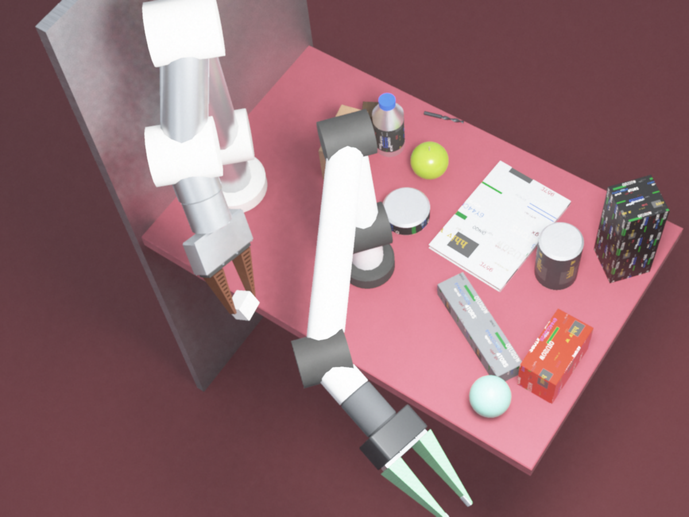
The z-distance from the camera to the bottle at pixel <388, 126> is 2.04 meters.
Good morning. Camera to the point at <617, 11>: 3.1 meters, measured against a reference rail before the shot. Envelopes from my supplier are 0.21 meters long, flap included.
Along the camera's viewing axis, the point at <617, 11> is 3.1 meters out.
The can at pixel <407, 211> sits 1.99 meters from the camera.
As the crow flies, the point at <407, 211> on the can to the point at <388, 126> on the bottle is 0.16 meters.
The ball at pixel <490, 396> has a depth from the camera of 1.77 meters.
